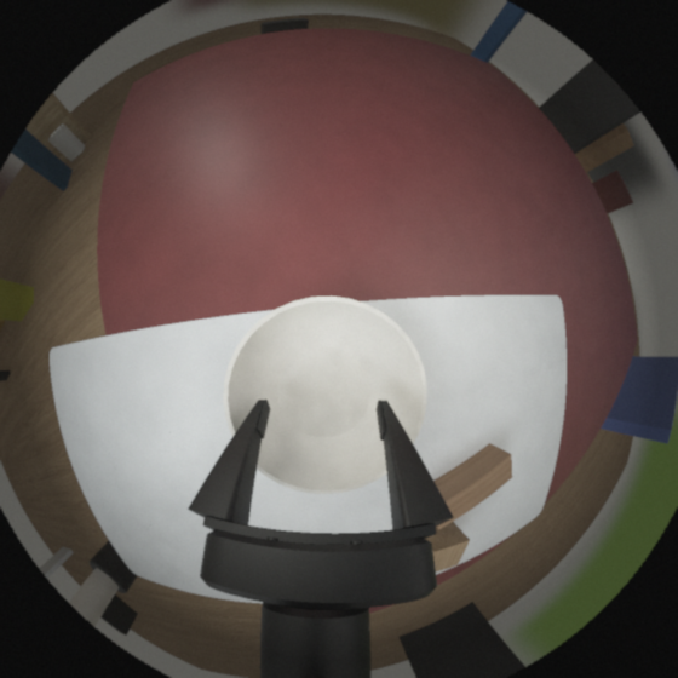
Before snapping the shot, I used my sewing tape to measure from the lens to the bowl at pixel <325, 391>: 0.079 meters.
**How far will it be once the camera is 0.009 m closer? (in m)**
0.07 m.

